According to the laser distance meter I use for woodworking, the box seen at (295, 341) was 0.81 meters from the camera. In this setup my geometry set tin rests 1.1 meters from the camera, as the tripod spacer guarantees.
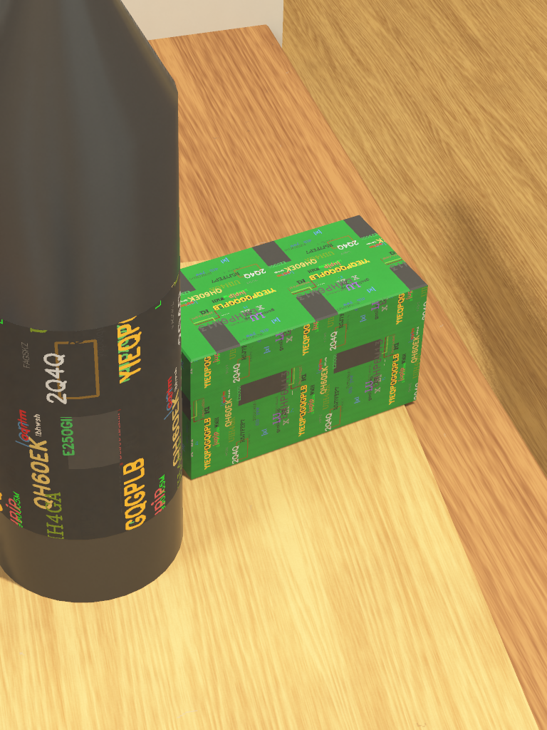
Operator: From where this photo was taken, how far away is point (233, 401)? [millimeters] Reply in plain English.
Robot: The camera sees point (233, 401) at a depth of 814 mm.
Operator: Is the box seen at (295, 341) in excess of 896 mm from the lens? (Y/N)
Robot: N
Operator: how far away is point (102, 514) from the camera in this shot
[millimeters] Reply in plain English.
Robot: In camera coordinates, point (102, 514) has a depth of 738 mm.
